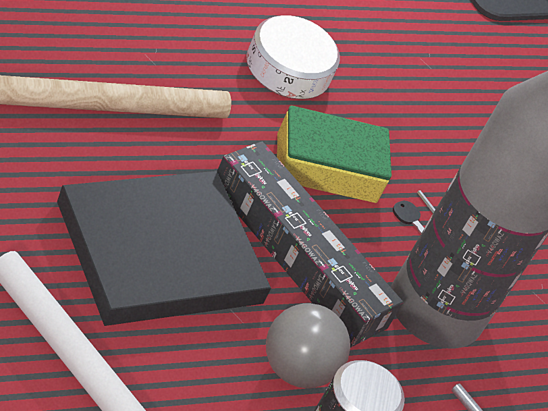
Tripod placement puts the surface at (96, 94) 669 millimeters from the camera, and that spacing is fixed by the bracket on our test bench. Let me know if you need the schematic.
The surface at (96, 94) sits 669 millimeters from the camera.
